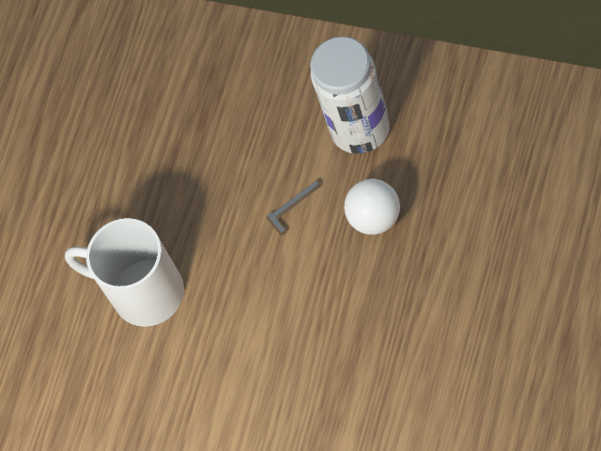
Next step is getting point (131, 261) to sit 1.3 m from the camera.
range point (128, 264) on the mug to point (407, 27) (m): 1
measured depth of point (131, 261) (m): 2.1
